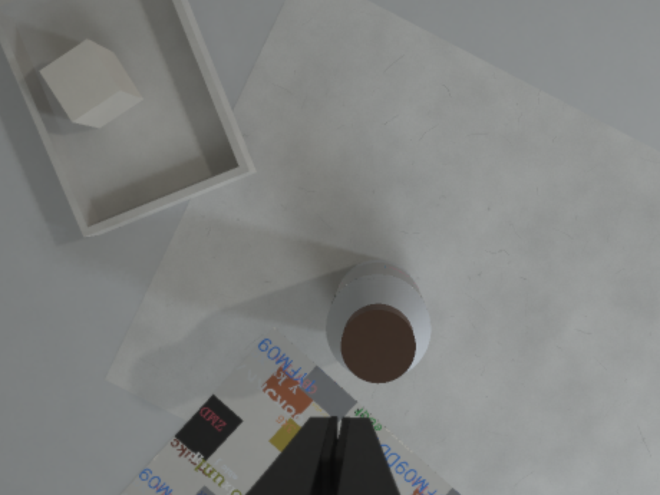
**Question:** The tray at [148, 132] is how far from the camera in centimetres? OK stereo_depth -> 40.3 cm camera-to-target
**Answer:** 40.3

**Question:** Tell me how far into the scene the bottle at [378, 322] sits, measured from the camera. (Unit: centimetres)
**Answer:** 28.4

